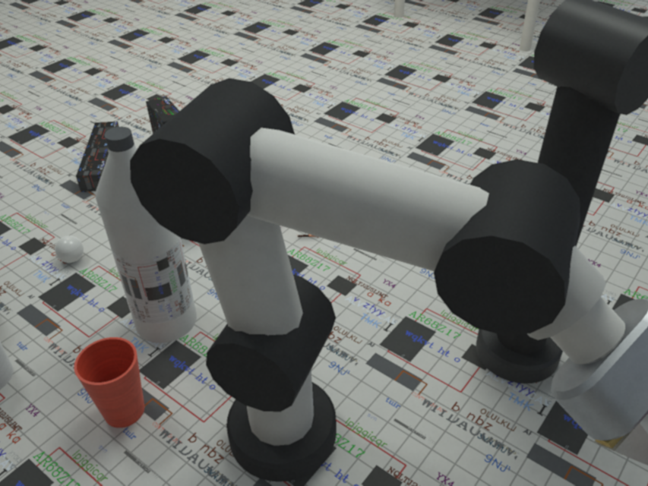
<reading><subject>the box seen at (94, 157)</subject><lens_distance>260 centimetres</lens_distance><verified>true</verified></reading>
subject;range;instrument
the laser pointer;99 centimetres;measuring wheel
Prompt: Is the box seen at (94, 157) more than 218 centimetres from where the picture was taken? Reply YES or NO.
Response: YES

